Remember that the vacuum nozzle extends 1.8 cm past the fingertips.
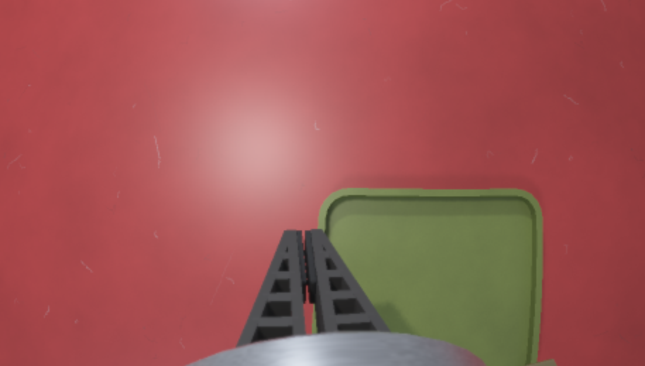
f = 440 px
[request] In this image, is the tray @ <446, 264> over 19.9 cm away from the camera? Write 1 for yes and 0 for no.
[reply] 1
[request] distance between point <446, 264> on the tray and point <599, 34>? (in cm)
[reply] Taking depth into account, point <446, 264> on the tray and point <599, 34> are 20.6 cm apart.
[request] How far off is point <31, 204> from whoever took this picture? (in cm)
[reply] The distance between the lens and point <31, 204> is 28.5 cm.
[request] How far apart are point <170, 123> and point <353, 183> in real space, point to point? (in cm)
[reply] Straight-line distance, point <170, 123> to point <353, 183>: 13 cm.
